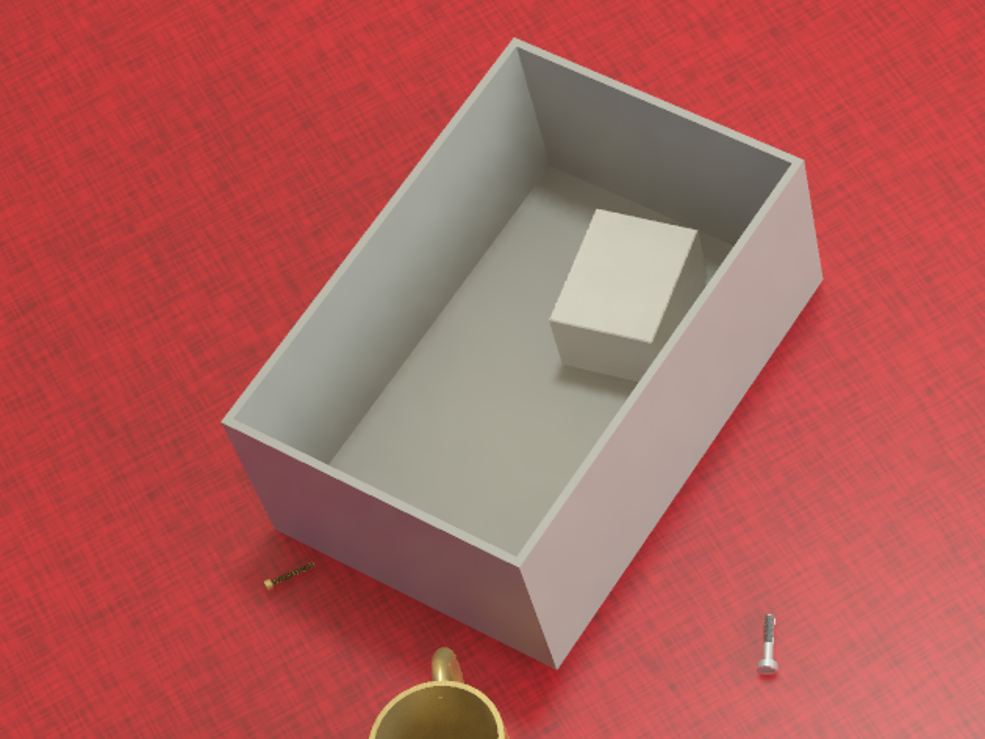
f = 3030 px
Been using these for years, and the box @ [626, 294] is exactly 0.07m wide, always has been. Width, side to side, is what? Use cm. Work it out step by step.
Physical size = 7.0 cm (your figure)
There's nothing to calculate: the width is 7.0 cm.
